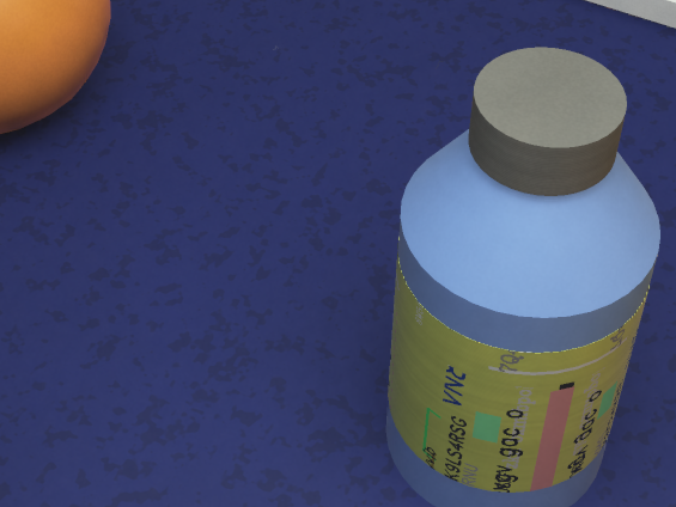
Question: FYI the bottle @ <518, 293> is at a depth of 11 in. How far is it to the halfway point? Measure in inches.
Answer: 5.5 in

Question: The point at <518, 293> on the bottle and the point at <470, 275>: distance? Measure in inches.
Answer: 0.4 in

